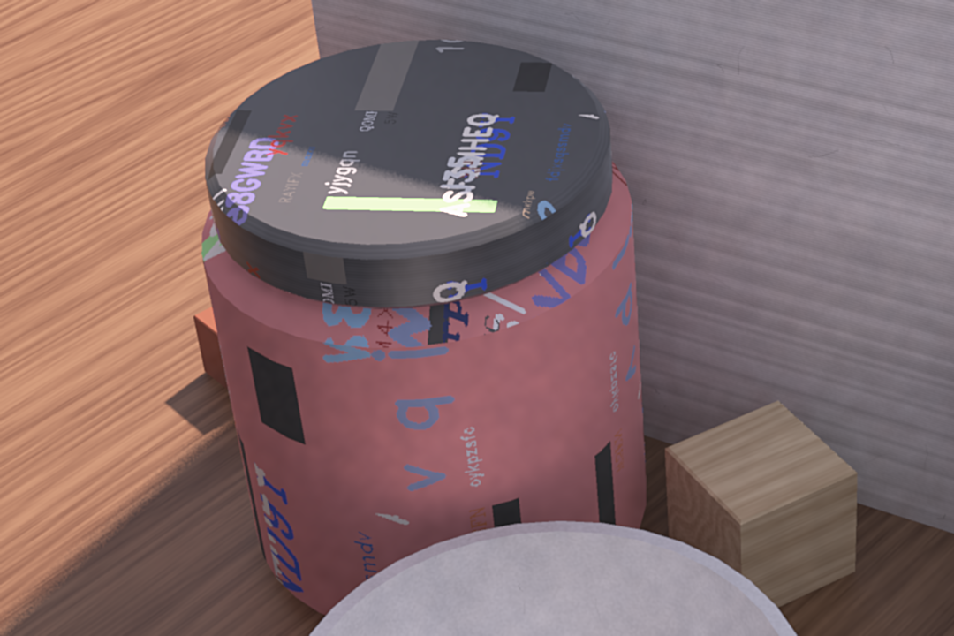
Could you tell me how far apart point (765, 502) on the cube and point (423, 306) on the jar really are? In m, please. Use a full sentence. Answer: Point (765, 502) on the cube and point (423, 306) on the jar are 0.088 metres apart.
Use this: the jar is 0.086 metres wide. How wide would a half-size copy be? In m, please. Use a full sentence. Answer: Going by the figure you gave, it's 0.043 metres.
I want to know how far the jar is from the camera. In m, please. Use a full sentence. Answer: Along the camera's viewing axis, the jar is 0.407 metres out.
